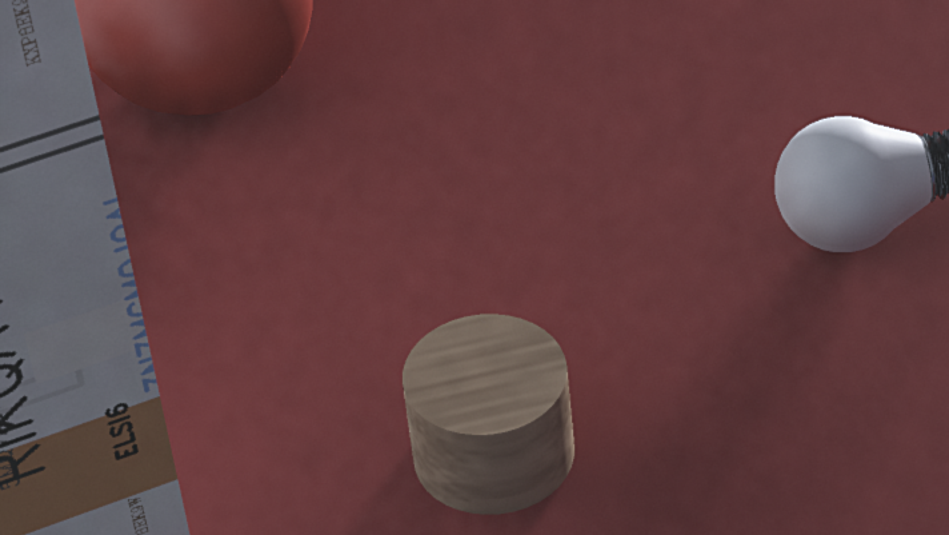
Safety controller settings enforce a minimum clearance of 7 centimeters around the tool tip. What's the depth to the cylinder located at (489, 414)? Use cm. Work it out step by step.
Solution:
Actual size ≈ 3.6 cm
Opposite edges: (409, 421), (569, 406)
Size in pixels = sqrt((569 - 409)^2 + (421 - 406)^2) = 161 px
Focal length ≈ 3740 px
Distance from the camera = focal length * actual size / size in pixels = 3740 * 3.6 / 161 = 83.6 cm
